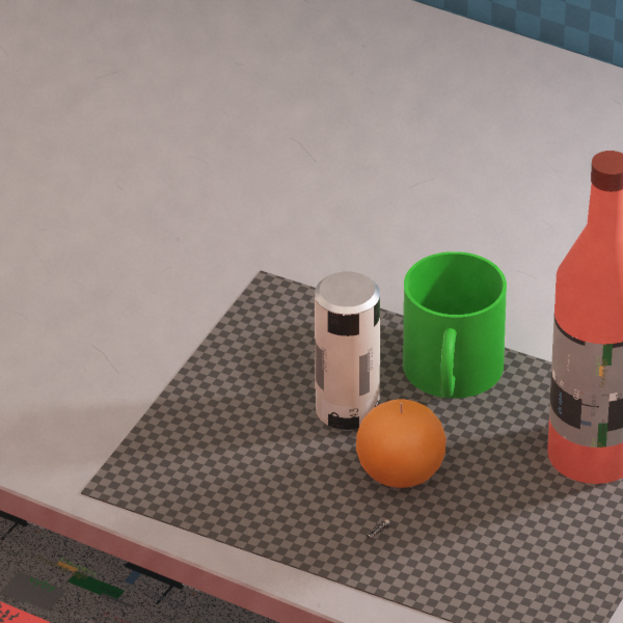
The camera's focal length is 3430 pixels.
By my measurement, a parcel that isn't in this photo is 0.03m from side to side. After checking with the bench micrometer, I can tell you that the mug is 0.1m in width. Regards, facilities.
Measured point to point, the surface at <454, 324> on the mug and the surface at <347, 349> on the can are 0.12m apart.
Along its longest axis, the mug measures 0.15m.
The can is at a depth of 3.32m.
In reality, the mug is 0.1m wide.
